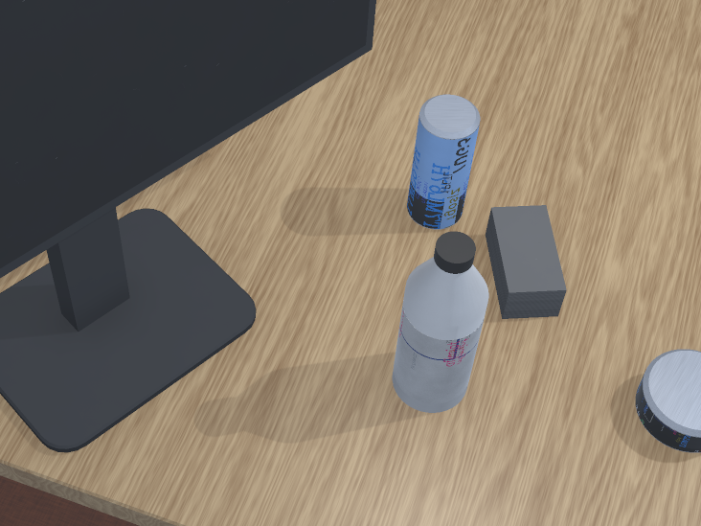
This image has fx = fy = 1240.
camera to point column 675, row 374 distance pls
Around 104.6 centimetres.

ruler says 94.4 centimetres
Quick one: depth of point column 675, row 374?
94.4 centimetres.

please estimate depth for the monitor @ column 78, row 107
Around 78.3 centimetres.

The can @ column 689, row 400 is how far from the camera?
Around 93.1 centimetres.

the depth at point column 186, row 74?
Around 83.9 centimetres.

